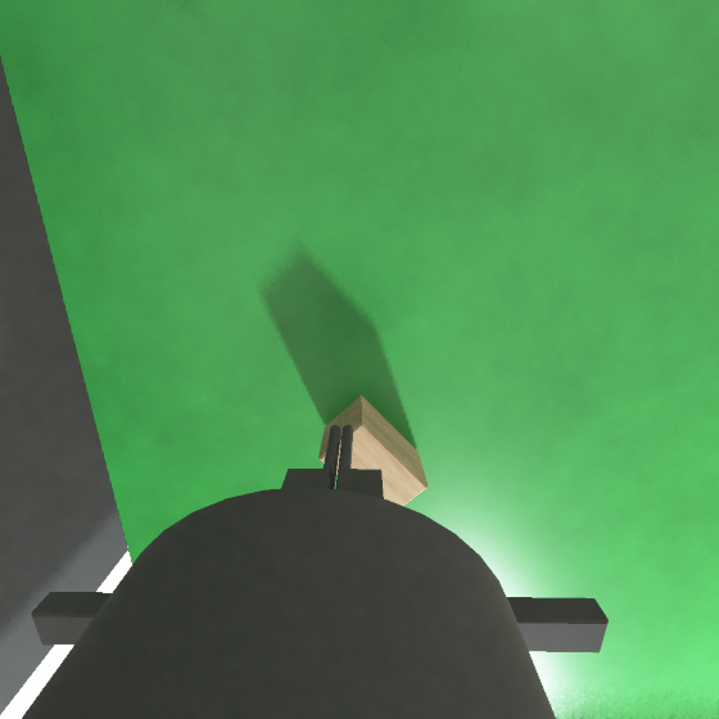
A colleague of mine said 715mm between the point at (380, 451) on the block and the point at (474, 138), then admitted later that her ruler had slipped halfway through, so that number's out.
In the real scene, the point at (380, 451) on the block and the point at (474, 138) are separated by 180mm, point to point.
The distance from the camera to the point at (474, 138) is 199mm.
